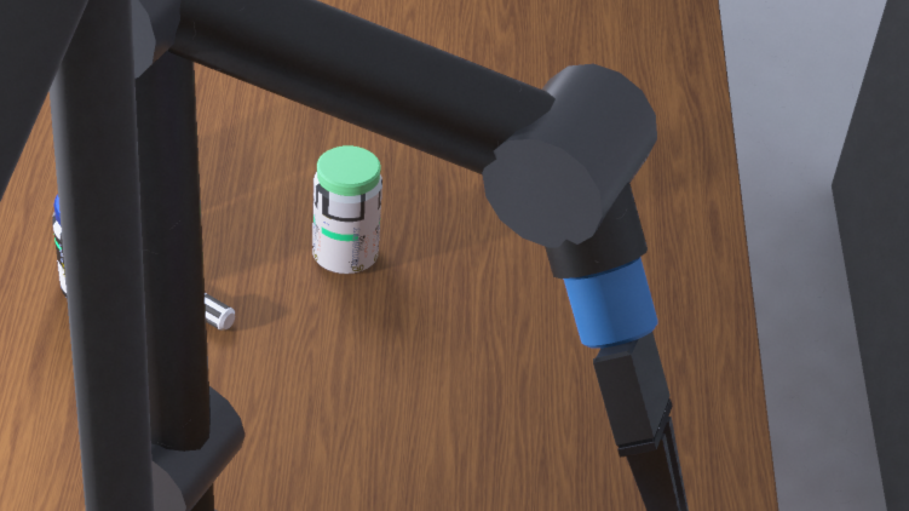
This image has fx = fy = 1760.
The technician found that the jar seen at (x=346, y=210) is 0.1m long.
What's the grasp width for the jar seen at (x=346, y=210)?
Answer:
0.05m
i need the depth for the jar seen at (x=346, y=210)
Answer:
1.35m
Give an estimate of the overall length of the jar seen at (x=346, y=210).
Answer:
0.1m
